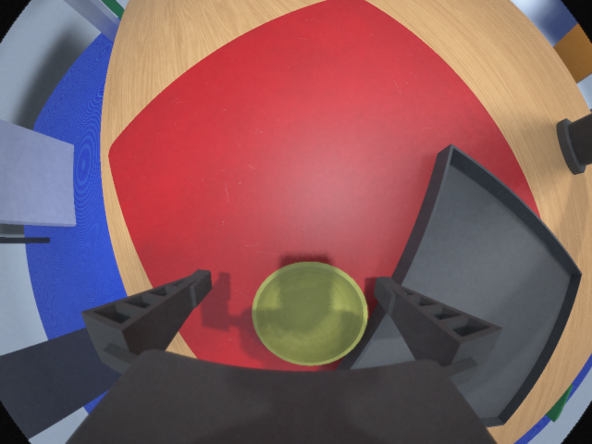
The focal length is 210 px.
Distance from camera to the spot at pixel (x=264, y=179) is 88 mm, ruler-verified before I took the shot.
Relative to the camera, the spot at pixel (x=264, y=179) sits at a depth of 88 mm.
